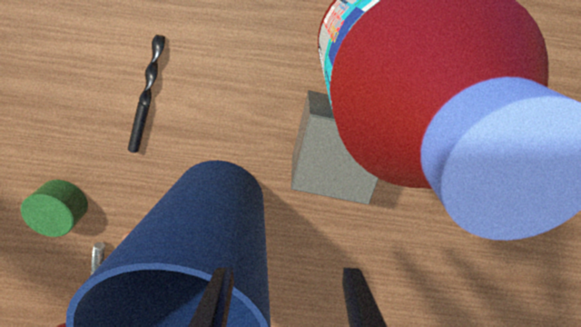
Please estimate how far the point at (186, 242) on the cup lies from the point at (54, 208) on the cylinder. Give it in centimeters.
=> 13.8 cm
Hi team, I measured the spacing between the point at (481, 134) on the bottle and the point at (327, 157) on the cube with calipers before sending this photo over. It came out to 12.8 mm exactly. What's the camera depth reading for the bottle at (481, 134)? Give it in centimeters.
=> 6.6 cm
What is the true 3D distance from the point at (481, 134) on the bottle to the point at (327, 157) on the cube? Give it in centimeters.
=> I think there's been a mix-up: it looks like 12.8 cm, not 12.8 mm.
